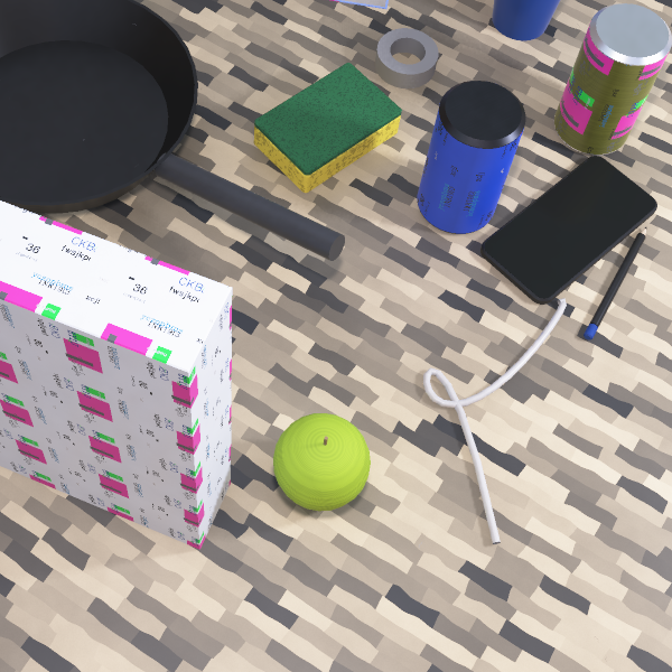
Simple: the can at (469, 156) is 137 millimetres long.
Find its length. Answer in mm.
137
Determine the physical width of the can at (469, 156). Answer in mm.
66
